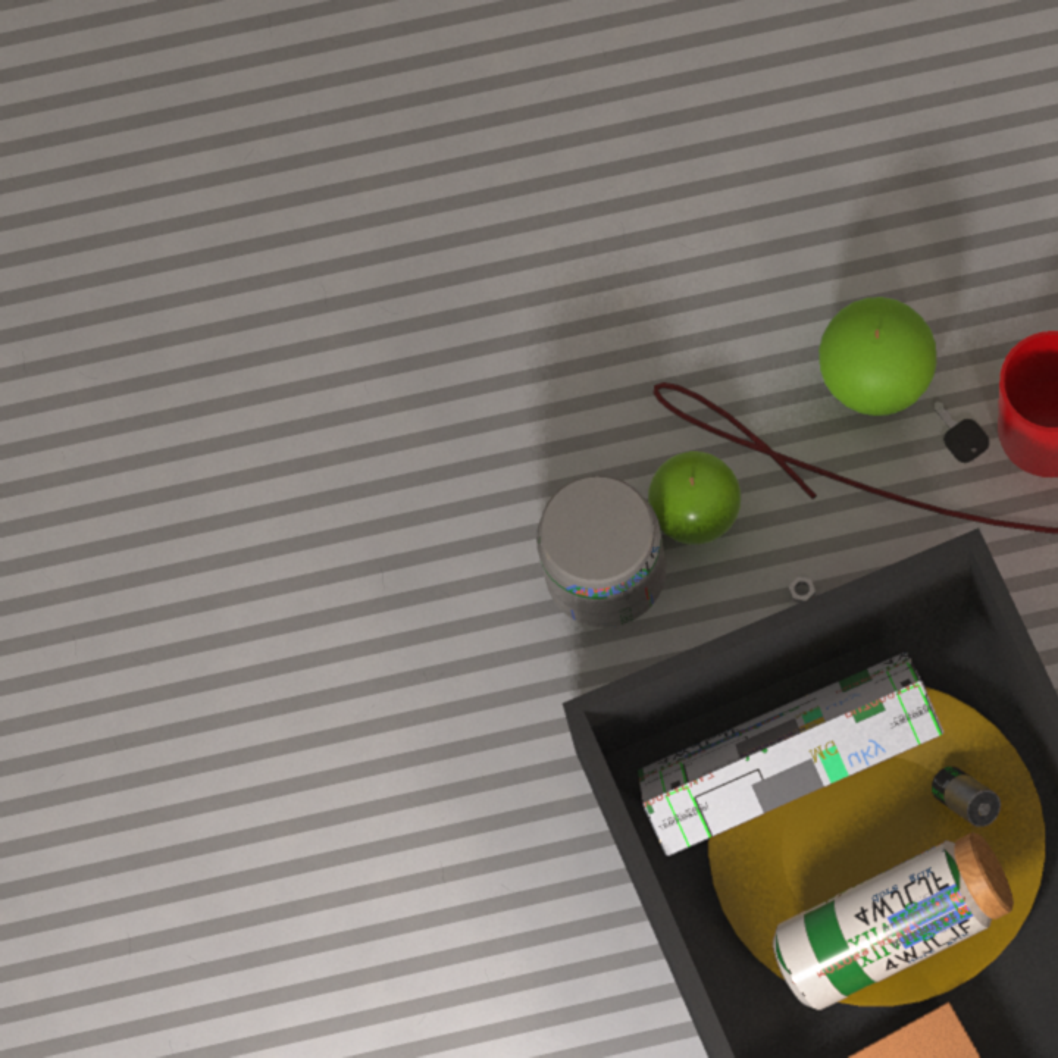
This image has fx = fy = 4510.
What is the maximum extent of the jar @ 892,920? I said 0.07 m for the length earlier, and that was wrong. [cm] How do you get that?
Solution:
Distance from the camera ≈ 294.1 cm
Edges: (783, 974), (1001, 867)
Size in the image = √((1001 − 783)² + (974 − 867)²) = 243 px
Physical size = distance from the camera × size in the image / focal length = 294.1 × 243 / 4510 = 15.8 cm
